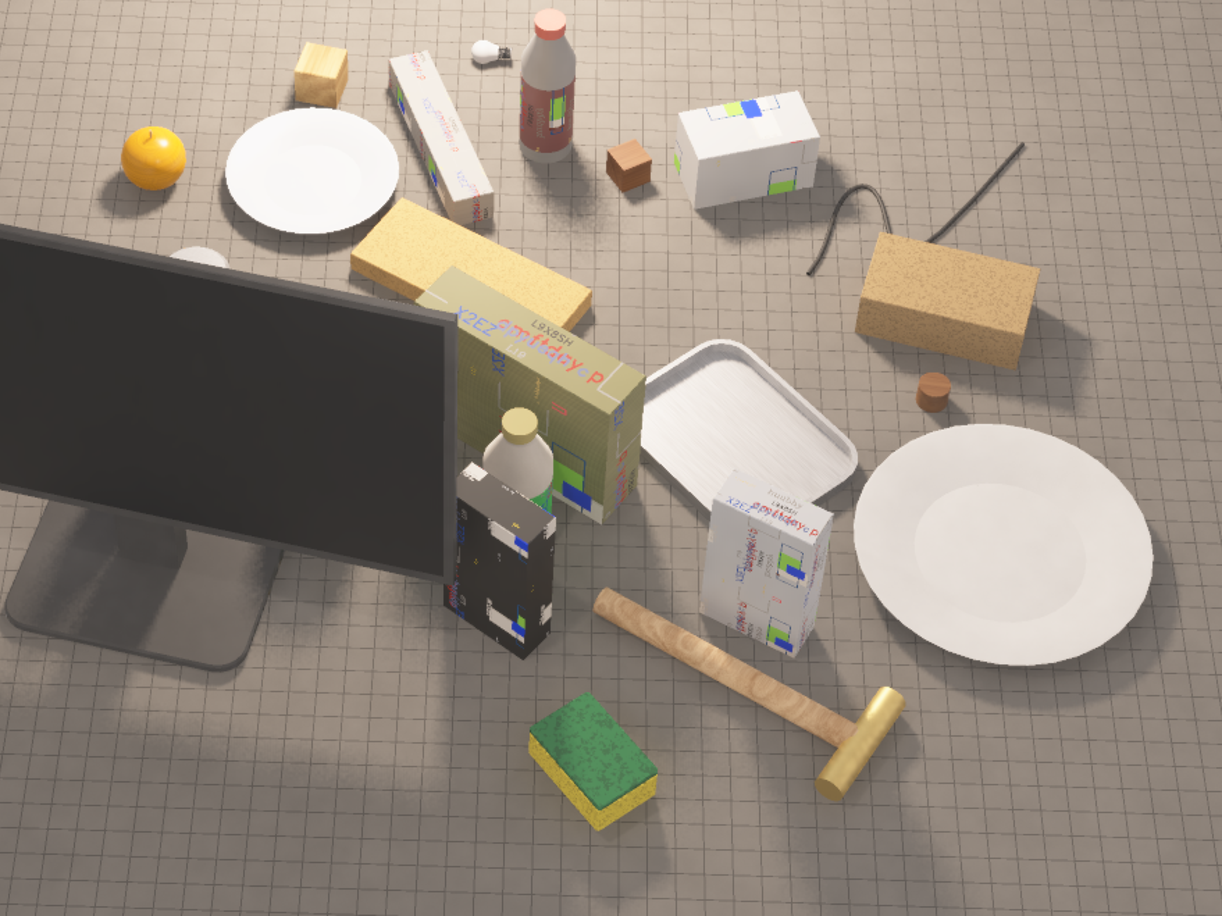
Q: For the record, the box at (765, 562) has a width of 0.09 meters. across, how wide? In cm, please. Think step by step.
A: Real size ≈ 9.0 cm (from the question)
There's nothing to calculate: the width is 9.0 cm.
